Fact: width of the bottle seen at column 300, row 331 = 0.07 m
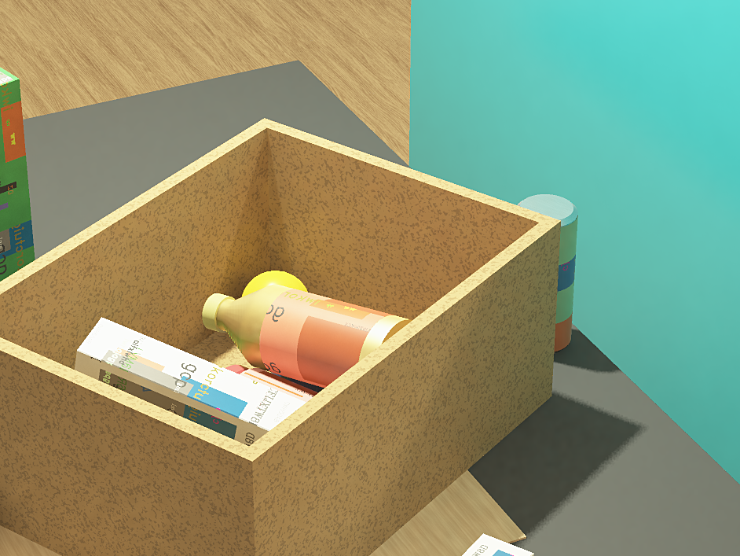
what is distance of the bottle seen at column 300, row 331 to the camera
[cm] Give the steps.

Real size = 7.0 cm (given)
Endpoints: (290, 378), (312, 294)
Size in pixels = √((312 − 290)² + (378 − 294)²) = 87 px
Focal length ≈ 2320 px
Distance from the camera = focal length × real size / size in pixels = 2320 × 7.0 / 87 = 186.7 cm
